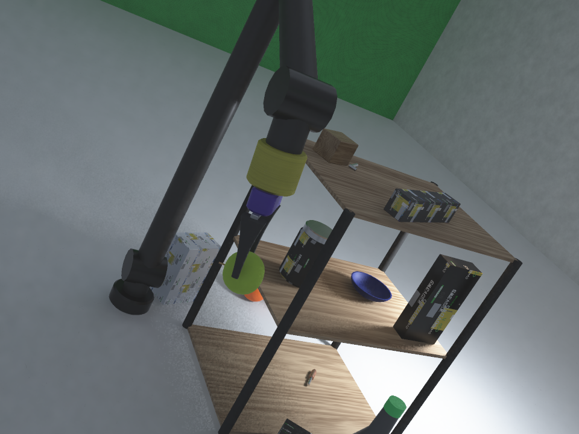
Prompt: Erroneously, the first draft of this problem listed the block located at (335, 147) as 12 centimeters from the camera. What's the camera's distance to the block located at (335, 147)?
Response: 121 centimeters

